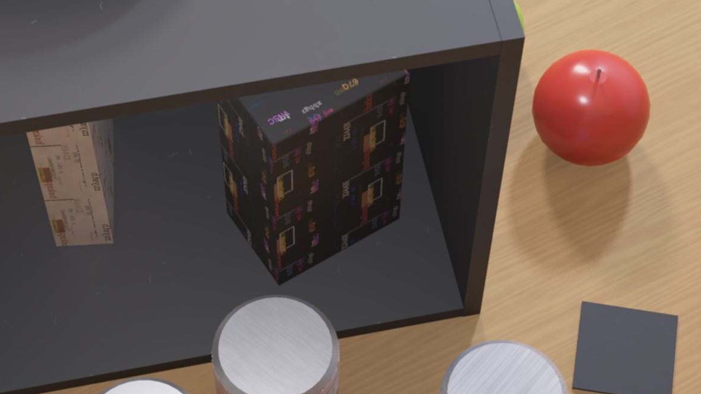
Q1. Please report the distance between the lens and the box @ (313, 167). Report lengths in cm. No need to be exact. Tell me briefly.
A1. About 105 cm.

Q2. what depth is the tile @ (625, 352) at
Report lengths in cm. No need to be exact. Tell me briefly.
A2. The camera is 114 cm from the tile @ (625, 352).

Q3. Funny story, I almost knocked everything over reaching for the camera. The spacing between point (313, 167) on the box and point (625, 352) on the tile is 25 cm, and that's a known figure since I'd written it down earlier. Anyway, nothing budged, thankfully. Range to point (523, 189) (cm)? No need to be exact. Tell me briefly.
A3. The camera is 122 cm from point (523, 189).

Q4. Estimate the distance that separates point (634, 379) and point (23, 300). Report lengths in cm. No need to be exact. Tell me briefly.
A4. I get 40 cm.

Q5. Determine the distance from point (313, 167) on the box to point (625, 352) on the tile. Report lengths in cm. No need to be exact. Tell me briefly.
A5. That's given as 25 cm.

